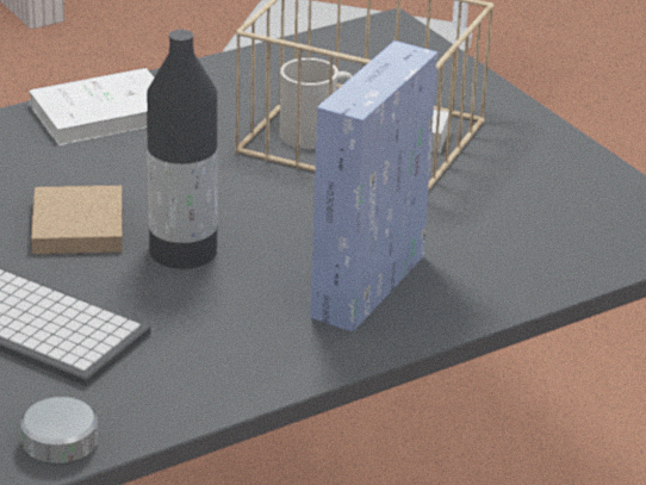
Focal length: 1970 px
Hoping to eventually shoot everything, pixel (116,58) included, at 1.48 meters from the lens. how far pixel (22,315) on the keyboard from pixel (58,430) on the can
0.26 meters
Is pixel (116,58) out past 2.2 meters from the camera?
Yes
